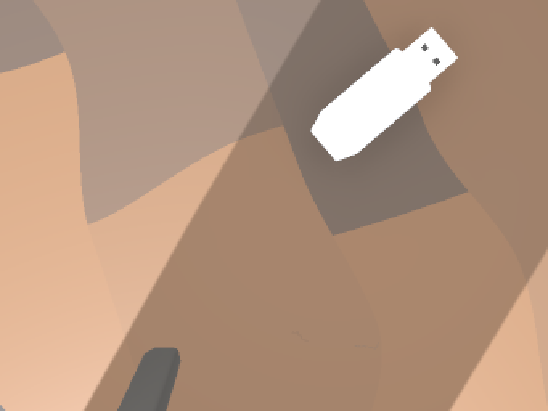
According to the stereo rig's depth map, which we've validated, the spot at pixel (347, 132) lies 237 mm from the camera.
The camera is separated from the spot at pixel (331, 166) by 248 mm.
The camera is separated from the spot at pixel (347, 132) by 237 mm.
